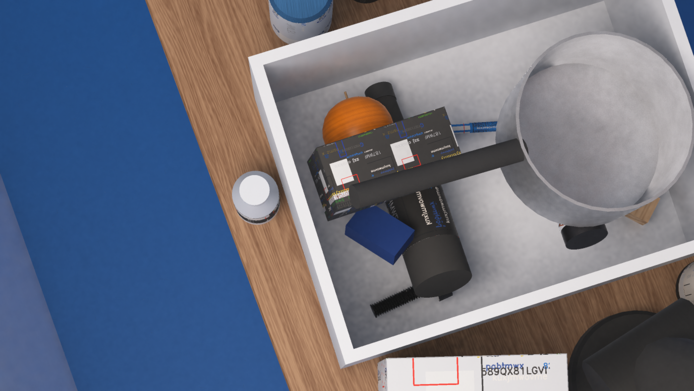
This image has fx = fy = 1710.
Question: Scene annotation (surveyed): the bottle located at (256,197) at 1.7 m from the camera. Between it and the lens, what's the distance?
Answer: The depth is 1.7 m.

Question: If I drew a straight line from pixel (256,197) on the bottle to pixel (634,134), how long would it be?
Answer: It comes to 0.38 m.

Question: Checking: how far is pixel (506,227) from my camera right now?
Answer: 1.81 m.

